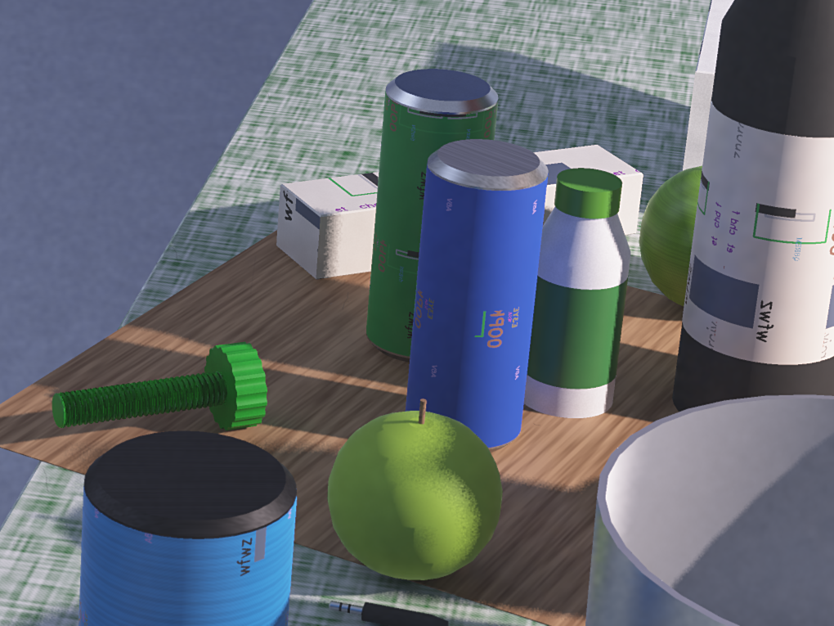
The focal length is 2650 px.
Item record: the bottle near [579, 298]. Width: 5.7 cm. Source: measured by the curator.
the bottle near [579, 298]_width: 5.7 cm
